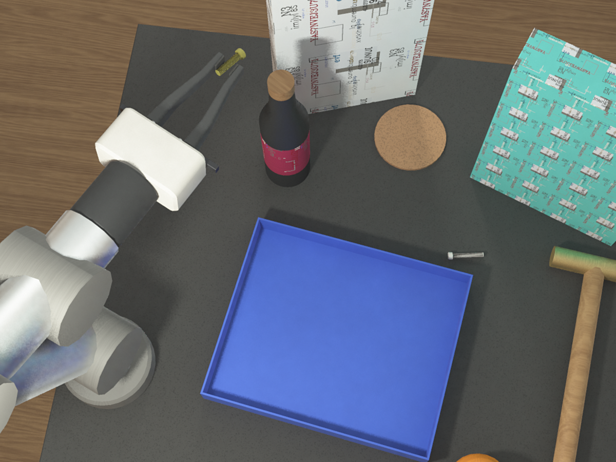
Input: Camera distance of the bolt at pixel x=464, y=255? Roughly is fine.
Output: About 46 inches.
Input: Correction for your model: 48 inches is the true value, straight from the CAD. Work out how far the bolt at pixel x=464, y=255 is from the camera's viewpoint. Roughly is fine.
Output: 48 inches, as you mentioned.
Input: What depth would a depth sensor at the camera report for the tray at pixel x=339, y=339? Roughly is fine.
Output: Depth: 47 inches.
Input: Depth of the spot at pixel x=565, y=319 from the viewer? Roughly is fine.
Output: 47 inches from the camera.
